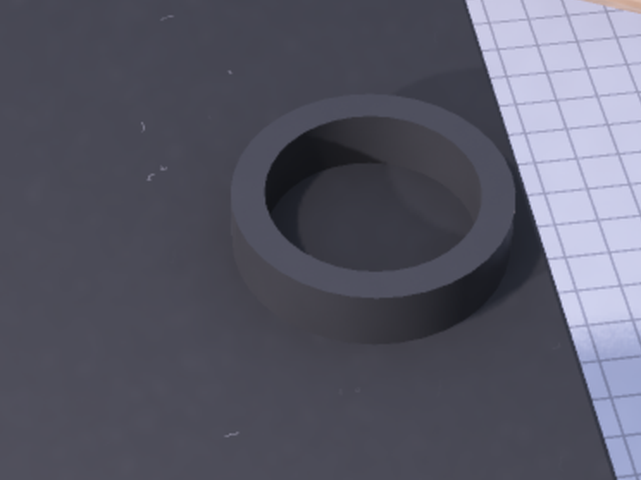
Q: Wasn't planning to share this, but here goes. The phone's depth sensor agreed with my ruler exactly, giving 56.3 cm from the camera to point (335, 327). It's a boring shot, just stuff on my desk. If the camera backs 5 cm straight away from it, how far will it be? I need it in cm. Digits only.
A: 61.3
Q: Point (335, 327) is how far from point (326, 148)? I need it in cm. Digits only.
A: 6.8
